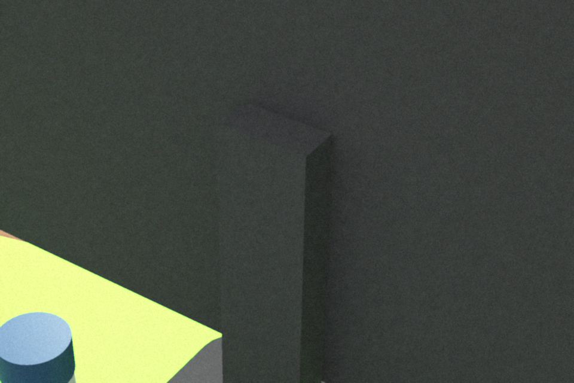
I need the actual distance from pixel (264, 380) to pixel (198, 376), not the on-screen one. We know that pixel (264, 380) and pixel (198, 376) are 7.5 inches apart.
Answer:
7.5 inches
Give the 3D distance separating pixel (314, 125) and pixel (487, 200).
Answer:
4.9 inches
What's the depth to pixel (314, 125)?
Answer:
31.5 inches
